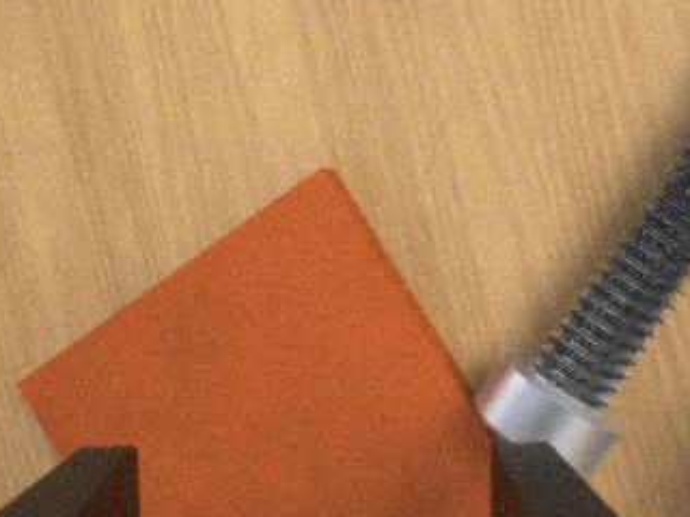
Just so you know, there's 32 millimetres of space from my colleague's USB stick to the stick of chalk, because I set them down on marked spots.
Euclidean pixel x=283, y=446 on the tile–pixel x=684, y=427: 77 millimetres
